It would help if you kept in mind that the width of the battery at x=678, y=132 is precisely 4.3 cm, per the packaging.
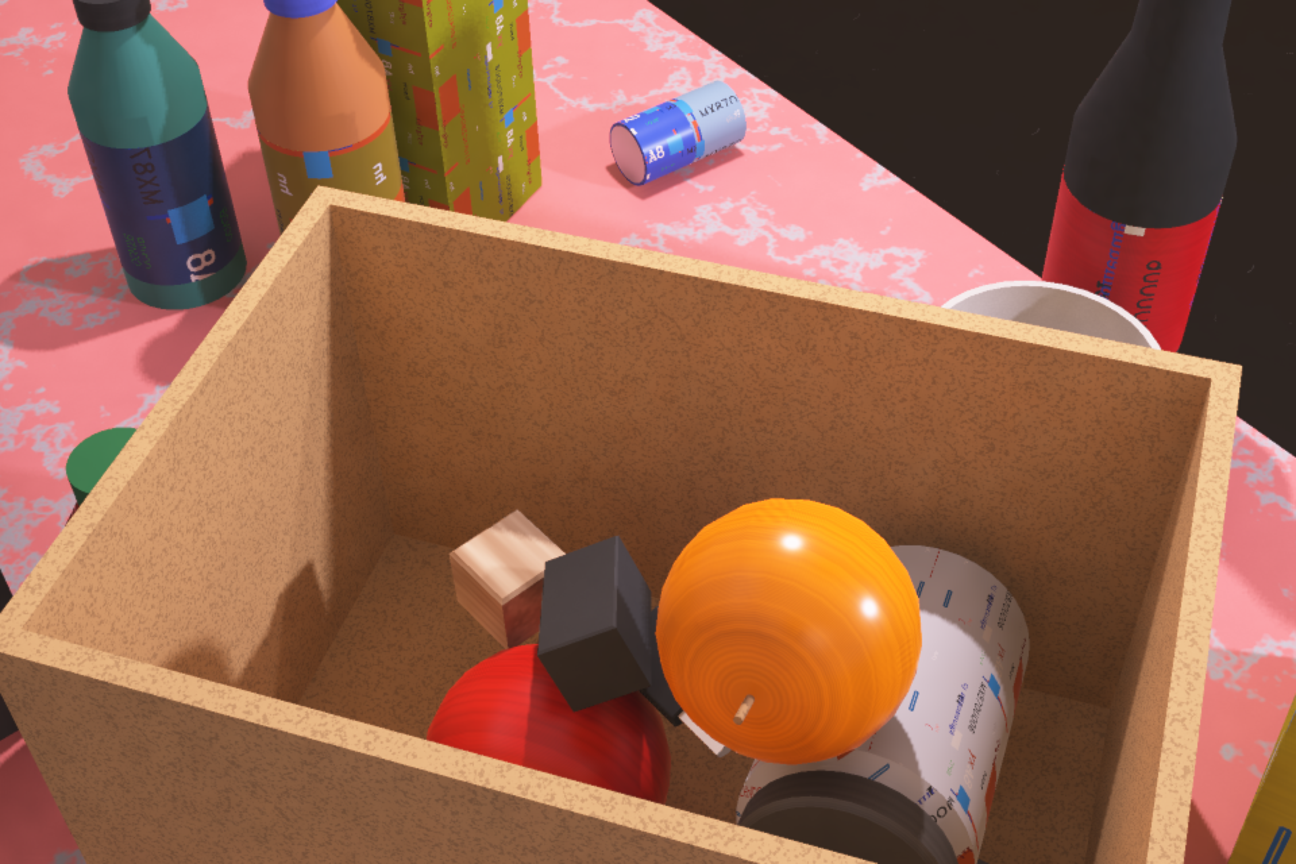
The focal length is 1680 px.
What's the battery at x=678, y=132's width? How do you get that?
Actual size = 4.3 cm (your figure)
So the width is 4.3 cm.
